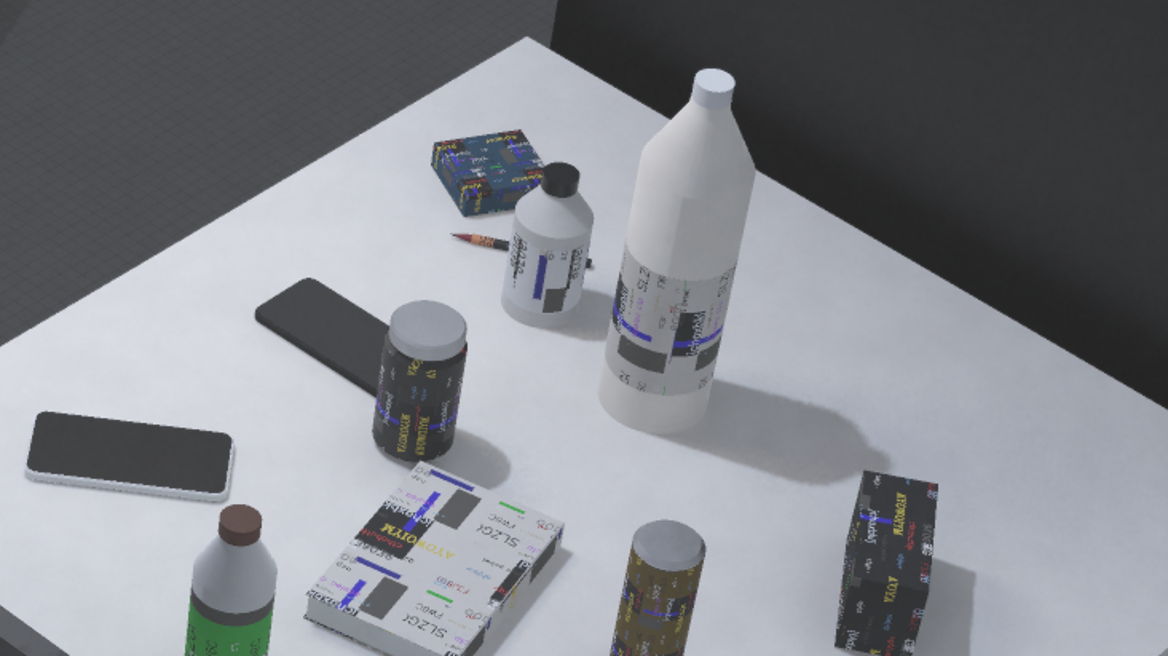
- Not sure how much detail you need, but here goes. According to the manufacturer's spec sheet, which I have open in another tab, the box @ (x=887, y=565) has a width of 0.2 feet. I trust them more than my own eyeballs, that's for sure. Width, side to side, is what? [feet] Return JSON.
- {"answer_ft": 0.2}
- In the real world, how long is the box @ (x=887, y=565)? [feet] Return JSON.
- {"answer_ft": 0.4}
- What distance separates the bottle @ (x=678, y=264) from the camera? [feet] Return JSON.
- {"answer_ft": 9.3}
